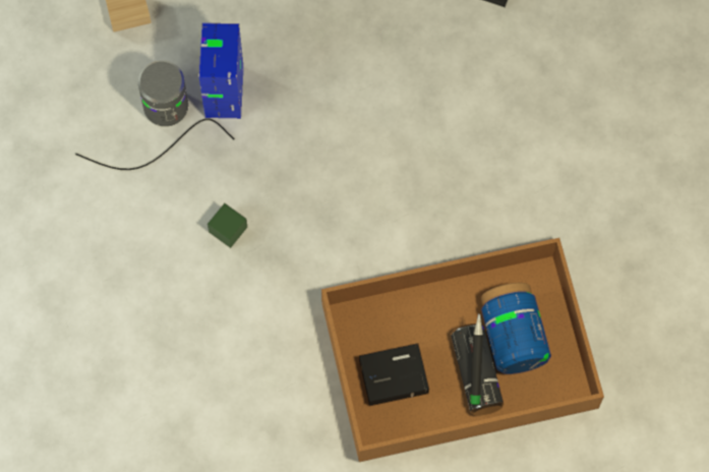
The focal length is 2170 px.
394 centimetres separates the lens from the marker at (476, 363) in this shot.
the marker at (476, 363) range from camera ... 394 centimetres
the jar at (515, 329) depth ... 397 centimetres
